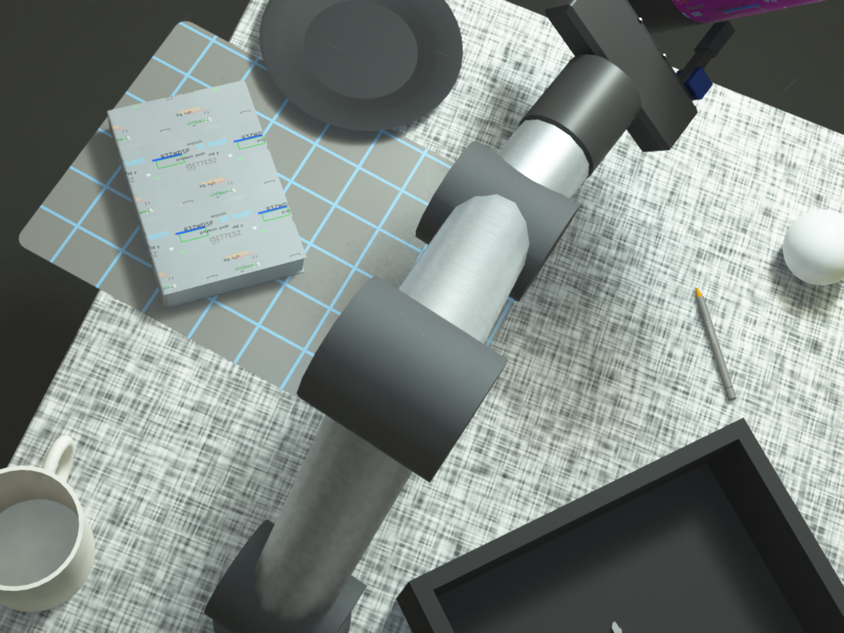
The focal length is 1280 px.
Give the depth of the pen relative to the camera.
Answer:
approx. 1.111 meters
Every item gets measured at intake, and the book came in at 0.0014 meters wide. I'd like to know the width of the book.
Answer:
Roughly 0.122 meters. The 0.0014 meters figure must have the wrong number or unit.
